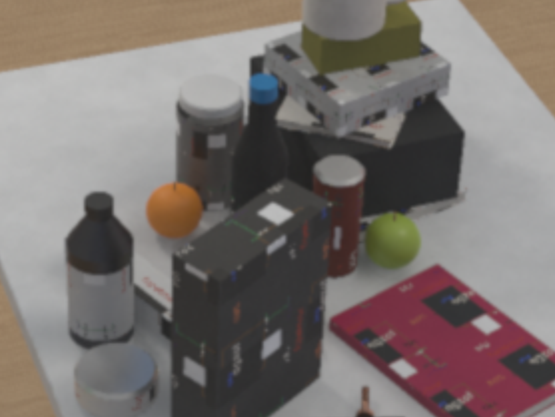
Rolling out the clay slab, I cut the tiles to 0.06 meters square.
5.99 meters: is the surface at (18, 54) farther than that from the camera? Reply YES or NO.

NO

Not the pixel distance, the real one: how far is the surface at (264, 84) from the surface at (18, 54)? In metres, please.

approximately 1.8 meters

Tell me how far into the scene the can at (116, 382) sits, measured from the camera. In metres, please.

approximately 2.06 meters

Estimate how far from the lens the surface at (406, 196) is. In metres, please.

approximately 2.32 meters

